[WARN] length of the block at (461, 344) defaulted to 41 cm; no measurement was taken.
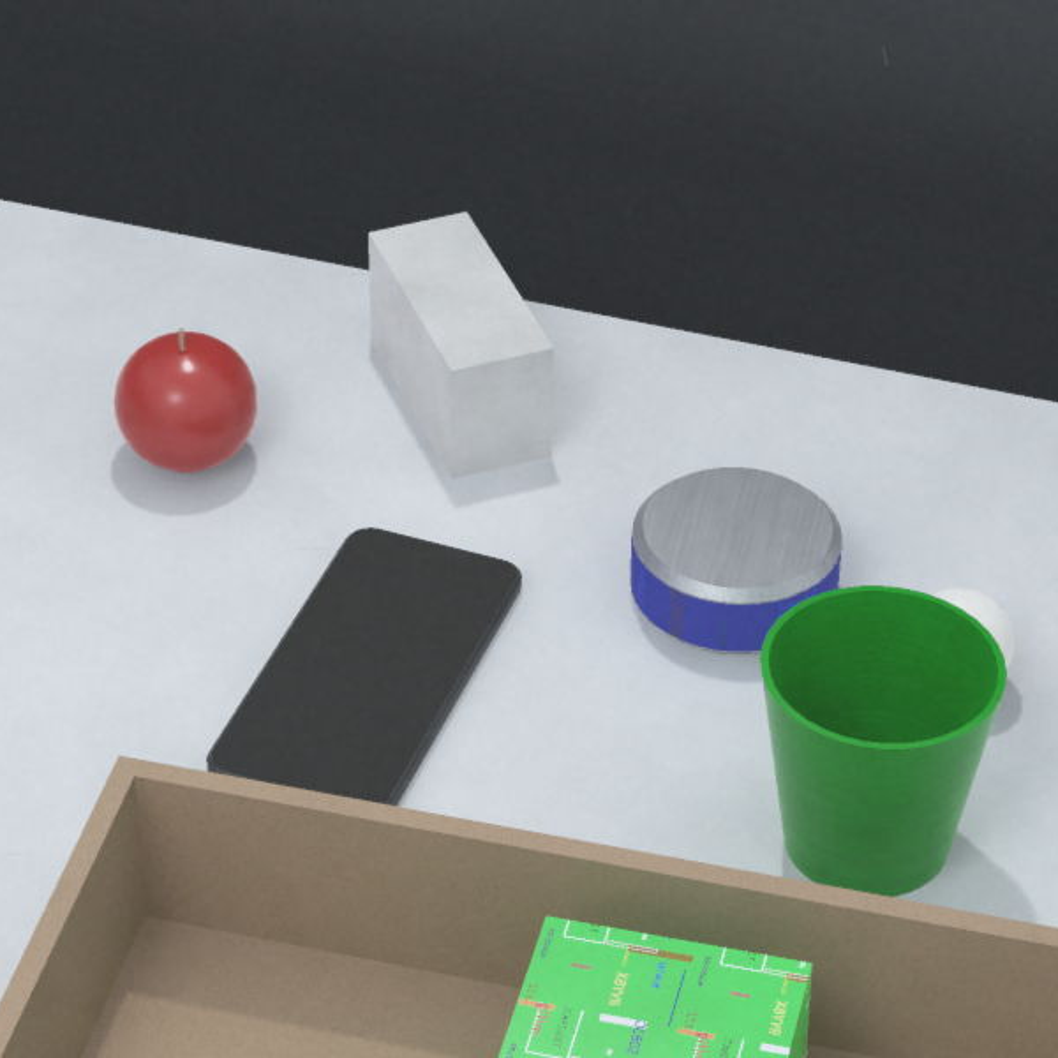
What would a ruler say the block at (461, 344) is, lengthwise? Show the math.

Depth ≈ 161.1 cm
Edges: (395, 228), (529, 459)
Span in the image = √((529 − 395)² + (459 − 228)²) = 267 px
Focal length ≈ 3720 px
True span = depth × span in the image ÷ focal length = 161.1 × 267 ÷ 3720 = 11.6 cm
